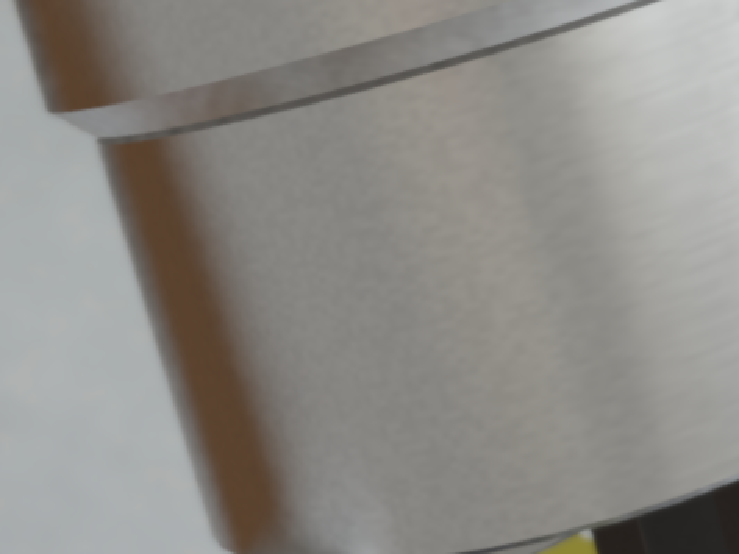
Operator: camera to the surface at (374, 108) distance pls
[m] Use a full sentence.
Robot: Seen from the camera, the surface at (374, 108) lies at a depth of 0.177 m.
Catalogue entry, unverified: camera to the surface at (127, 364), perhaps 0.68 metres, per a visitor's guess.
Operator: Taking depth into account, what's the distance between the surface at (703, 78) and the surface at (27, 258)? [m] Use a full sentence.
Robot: The vector from the surface at (703, 78) to the surface at (27, 258) has a length of 0.611 m.
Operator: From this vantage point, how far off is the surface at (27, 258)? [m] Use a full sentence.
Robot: The camera is separated from the surface at (27, 258) by 0.778 m.
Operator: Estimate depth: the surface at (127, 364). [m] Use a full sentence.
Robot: The depth of the surface at (127, 364) is 0.746 m.
